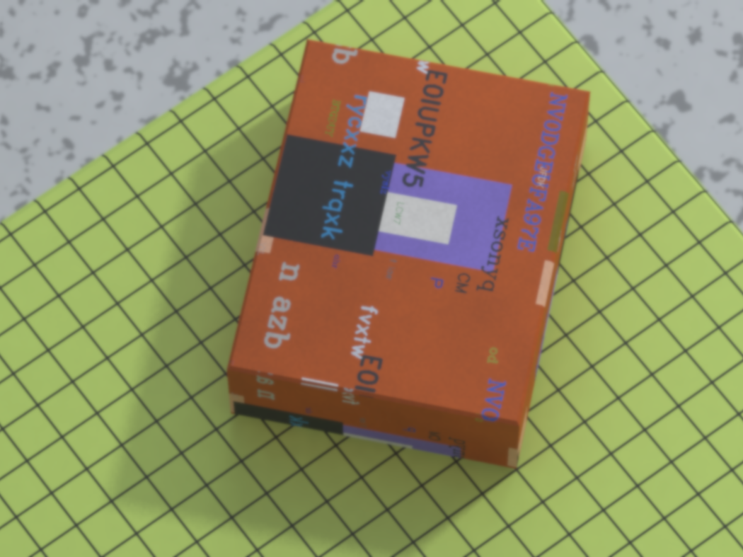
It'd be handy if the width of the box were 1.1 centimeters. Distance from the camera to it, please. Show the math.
Real size ≈ 6.7 cm
Opposite edges: (263, 221), (555, 283)
Size in pixels = √((555 − 263)² + (283 − 221)²) = 299 px
Focal length ≈ 4300 px
Distance = focal length × real size / size in pixels = 4300 × 6.7 / 299 = 96.4 cm
